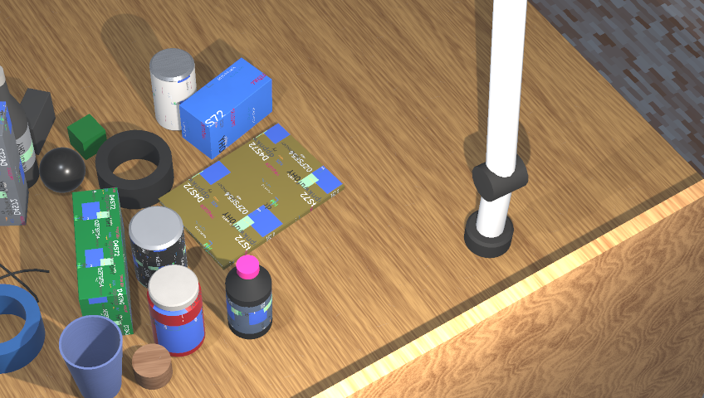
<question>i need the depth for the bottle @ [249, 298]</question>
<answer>1.83 m</answer>
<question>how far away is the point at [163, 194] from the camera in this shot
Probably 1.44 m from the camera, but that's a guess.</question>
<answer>2.04 m</answer>
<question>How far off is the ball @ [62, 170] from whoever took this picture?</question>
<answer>2 m</answer>
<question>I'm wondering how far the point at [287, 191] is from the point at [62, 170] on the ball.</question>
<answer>0.33 m</answer>
